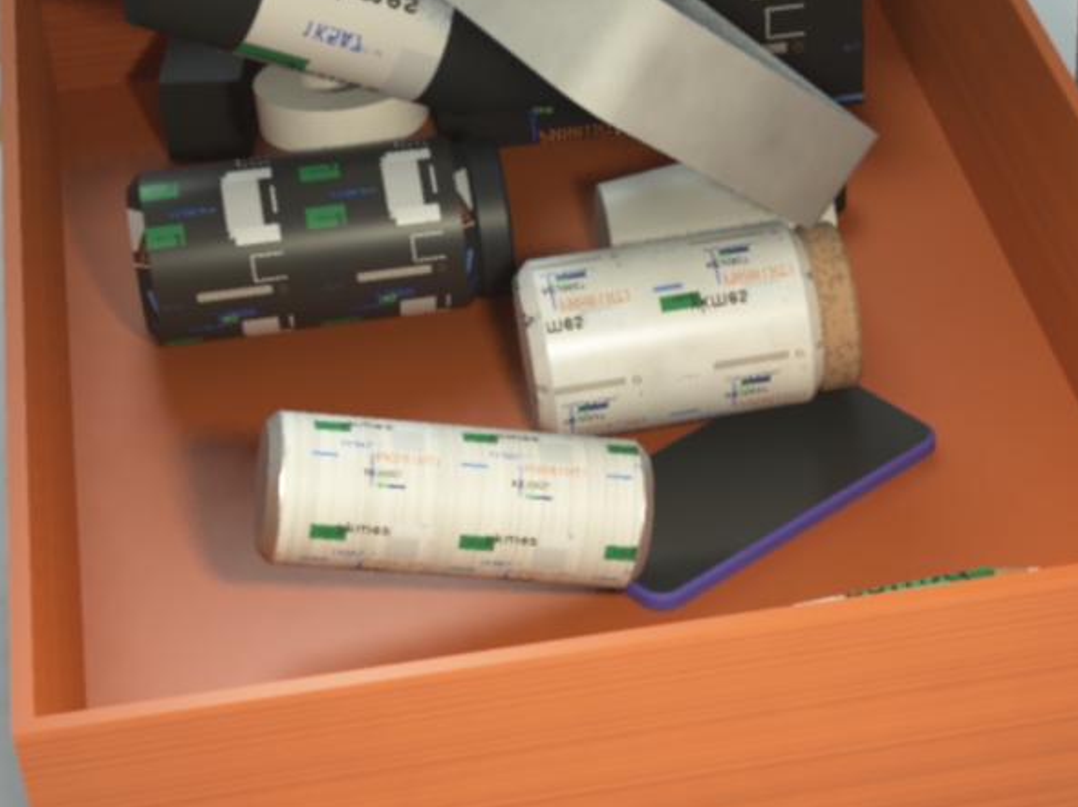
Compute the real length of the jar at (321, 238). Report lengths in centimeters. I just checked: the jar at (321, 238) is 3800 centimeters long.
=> That 3800 centimeters doesn't fit this picture. I'd estimate 14.7 centimeters.
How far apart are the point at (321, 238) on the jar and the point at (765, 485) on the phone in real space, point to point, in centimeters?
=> Roughly 20.9 centimeters
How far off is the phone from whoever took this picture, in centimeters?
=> Roughly 111.4 centimeters
